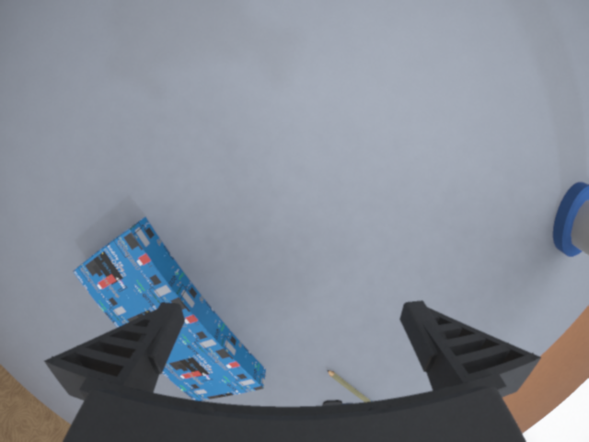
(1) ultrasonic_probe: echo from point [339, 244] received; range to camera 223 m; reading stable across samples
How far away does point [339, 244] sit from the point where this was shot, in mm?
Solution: It looks closer to 223 millimeters, so I'd double-check that 223 m.
